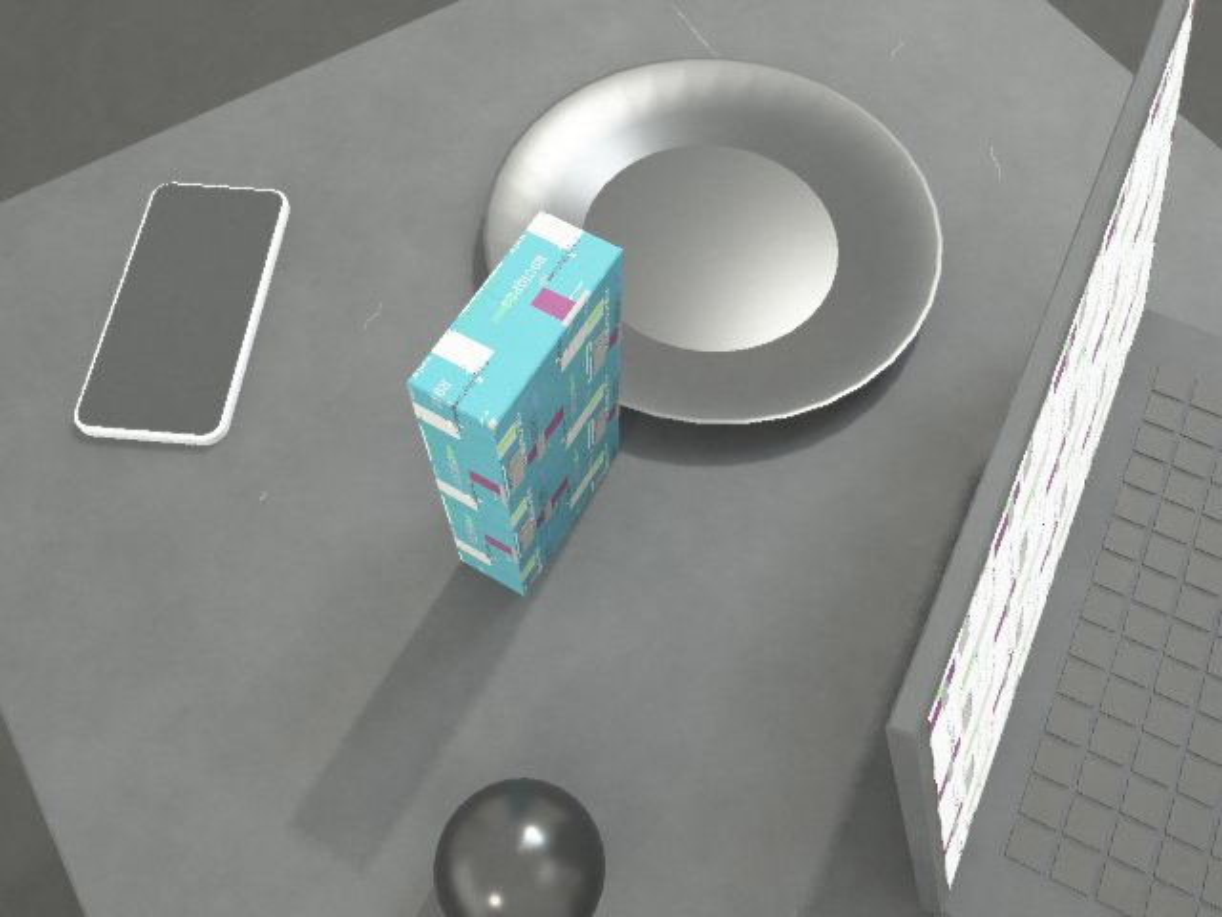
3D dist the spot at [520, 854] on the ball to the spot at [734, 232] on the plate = 35.4 cm.
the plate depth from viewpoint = 60.8 cm.
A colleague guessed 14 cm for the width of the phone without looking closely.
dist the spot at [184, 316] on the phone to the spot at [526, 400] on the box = 27.6 cm.
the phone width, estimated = 7.9 cm.
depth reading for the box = 38.6 cm.
